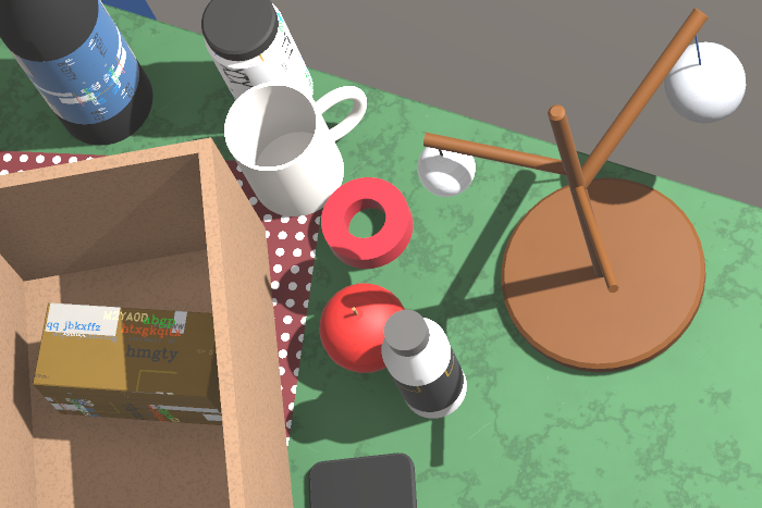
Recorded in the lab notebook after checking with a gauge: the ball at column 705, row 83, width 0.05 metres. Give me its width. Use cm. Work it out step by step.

Real size = 5.0 cm (your figure)
No estimate is needed, so the answer is 5.0 cm.
